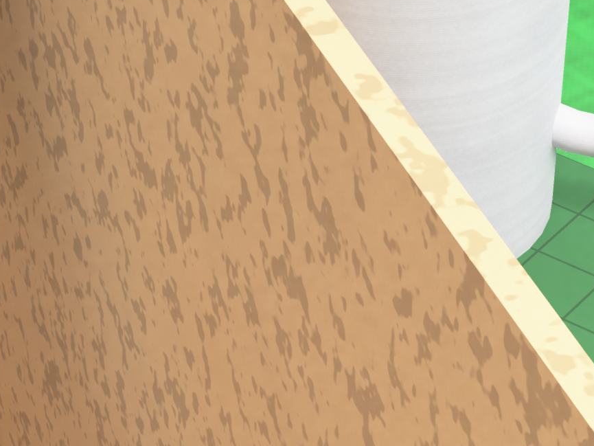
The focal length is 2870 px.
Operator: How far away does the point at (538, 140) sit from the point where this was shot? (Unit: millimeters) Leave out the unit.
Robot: 644
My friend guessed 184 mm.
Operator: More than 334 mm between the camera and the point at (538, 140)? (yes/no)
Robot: yes
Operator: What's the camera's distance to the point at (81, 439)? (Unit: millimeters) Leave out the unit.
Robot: 487
